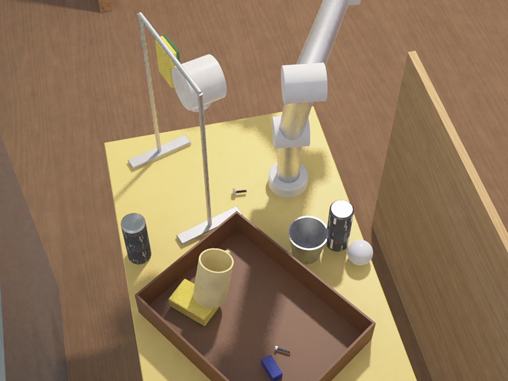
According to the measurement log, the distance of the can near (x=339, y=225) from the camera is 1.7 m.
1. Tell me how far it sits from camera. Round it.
1.7 m
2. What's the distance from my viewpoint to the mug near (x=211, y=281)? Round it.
~1.6 m
